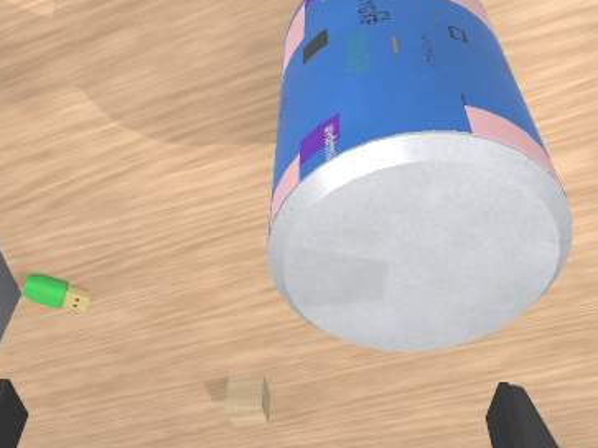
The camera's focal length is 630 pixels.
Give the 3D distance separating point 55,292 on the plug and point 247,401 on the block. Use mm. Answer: 125
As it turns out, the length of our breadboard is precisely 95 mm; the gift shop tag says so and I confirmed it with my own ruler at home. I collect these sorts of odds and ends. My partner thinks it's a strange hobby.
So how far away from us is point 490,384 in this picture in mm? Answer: 376
